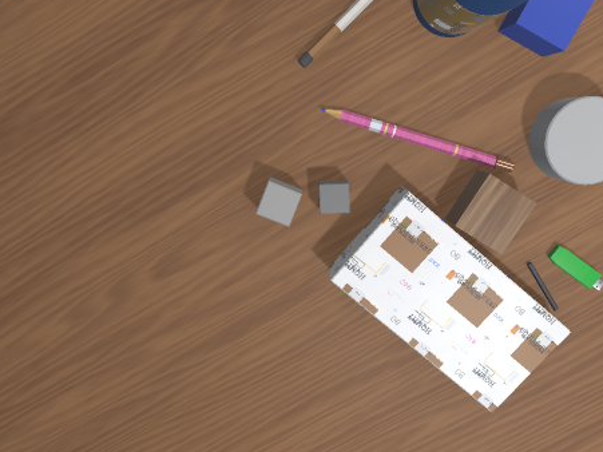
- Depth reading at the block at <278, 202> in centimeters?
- It's 37.9 cm away.
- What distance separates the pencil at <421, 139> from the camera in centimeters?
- I'd say 38.6 cm.
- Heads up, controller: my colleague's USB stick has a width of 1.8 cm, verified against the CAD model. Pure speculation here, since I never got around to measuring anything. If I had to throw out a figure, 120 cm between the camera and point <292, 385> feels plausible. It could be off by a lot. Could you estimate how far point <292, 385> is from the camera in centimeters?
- Depth: 42.9 cm.
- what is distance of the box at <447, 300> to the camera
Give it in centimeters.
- I'd estimate 38.1 cm.
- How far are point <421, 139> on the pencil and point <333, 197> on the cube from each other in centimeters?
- Somewhere around 7.1 cm.
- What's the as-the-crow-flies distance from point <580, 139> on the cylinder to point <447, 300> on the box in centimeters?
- 13.3 cm or so.
